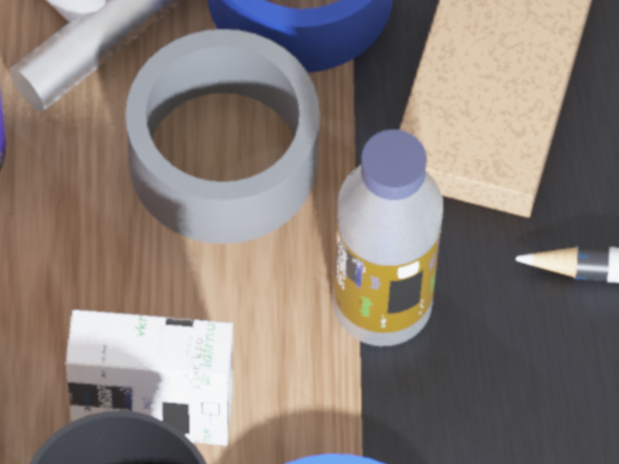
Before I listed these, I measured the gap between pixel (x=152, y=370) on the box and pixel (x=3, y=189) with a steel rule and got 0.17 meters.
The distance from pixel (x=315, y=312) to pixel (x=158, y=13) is 0.17 meters.
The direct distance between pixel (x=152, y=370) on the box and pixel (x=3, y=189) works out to 0.17 meters.
